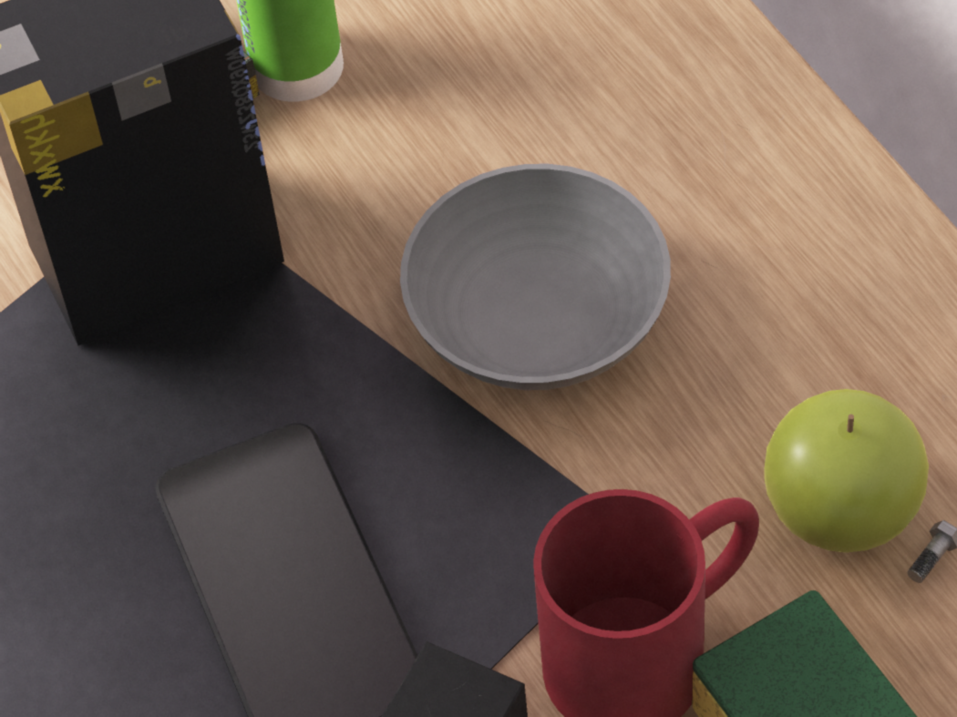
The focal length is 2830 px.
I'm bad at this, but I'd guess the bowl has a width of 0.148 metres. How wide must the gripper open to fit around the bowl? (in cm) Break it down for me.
Depth ≈ 124.6 cm
Endpoints: (400, 276), (670, 276)
Apparent size = 670 - 400 = 270 px
True size = depth × apparent size / focal length = 124.6 × 270 / 2830 = 11.9 cm
